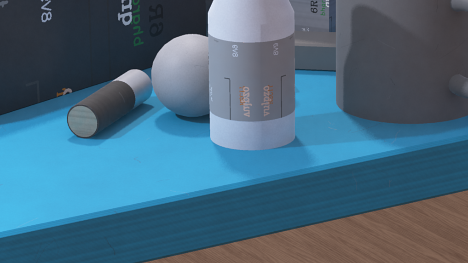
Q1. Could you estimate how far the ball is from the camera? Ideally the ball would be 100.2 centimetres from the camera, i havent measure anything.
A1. About 108.1 centimetres

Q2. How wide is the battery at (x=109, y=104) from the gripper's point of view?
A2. About 1.8 centimetres

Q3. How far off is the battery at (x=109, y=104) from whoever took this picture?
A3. About 108.2 centimetres

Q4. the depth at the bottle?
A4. About 103.7 centimetres

